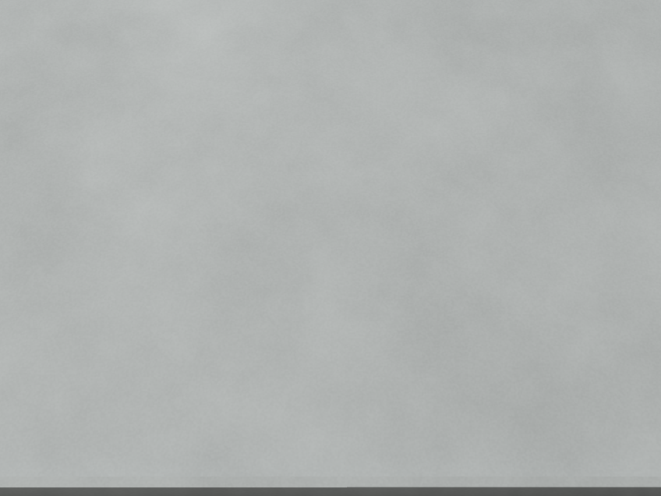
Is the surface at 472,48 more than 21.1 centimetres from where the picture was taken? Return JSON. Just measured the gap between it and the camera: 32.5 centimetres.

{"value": true}

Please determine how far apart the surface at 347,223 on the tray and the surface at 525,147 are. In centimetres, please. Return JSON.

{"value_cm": 5.9}

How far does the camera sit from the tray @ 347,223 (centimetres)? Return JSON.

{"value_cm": 29.2}

